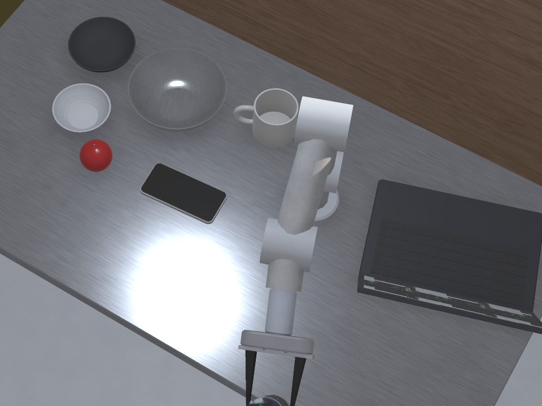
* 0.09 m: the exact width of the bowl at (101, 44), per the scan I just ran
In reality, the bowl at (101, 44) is 0.09 m wide.
